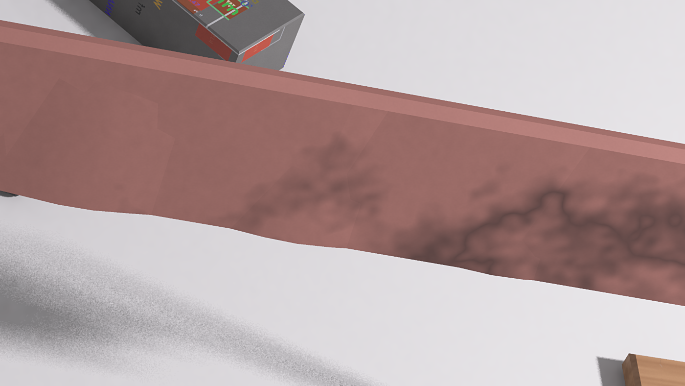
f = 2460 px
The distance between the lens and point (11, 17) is 1094 mm.
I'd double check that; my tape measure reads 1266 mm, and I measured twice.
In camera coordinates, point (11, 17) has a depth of 1266 mm.
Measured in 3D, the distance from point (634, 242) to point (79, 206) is 227 mm.
